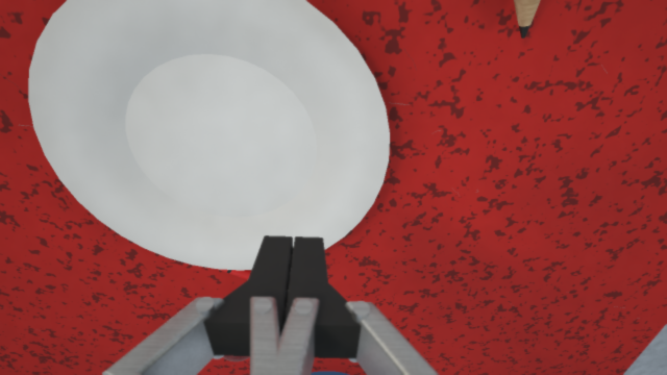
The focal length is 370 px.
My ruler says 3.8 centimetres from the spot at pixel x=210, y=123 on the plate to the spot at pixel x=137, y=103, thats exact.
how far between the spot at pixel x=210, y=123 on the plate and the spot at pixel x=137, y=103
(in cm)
The answer is 3.8 centimetres.
